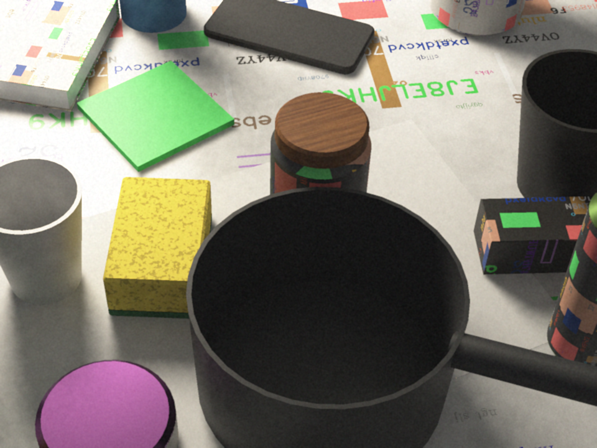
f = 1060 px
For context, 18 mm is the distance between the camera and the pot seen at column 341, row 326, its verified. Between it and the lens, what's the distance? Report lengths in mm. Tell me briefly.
18 mm can't be right. It looks like about 732 mm.
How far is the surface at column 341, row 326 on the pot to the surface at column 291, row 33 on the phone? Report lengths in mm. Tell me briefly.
Estimated: 322 mm.
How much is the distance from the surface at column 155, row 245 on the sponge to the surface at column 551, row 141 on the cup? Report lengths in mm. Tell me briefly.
They're about 289 mm apart.
